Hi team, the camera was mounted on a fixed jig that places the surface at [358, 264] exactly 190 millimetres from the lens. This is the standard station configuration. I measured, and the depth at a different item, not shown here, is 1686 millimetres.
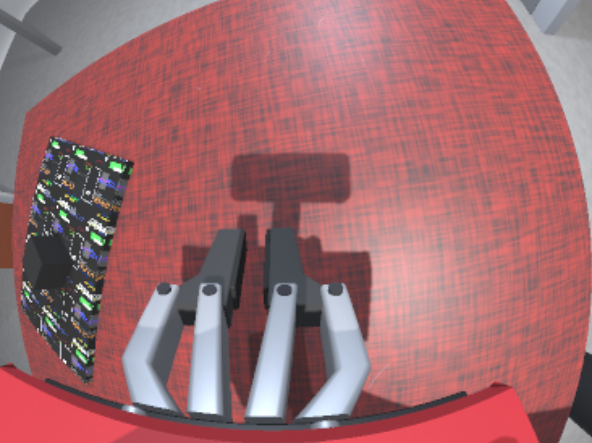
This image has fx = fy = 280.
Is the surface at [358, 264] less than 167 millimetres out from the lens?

Nope

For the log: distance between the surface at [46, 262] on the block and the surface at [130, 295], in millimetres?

Approx. 100 millimetres

